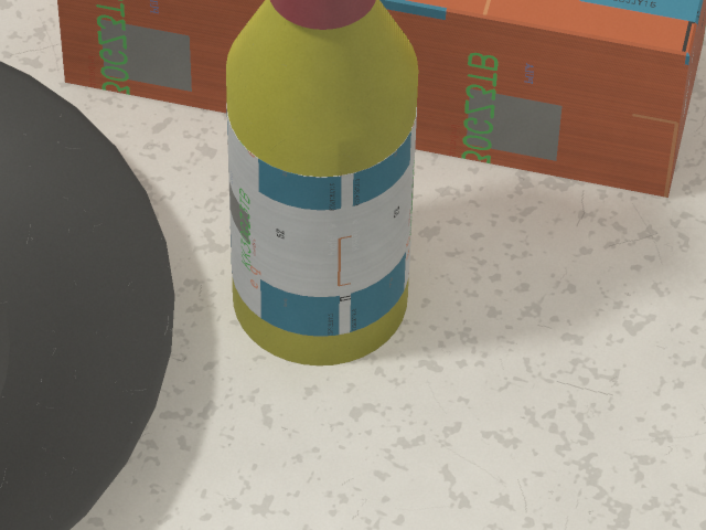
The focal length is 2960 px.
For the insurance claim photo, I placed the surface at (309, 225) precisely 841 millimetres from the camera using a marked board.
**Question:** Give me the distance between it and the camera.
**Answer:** 841 millimetres

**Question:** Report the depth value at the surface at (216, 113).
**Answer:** 956 millimetres

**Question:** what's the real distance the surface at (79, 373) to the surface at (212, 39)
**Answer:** 122 millimetres

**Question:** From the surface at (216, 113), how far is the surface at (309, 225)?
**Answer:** 125 millimetres

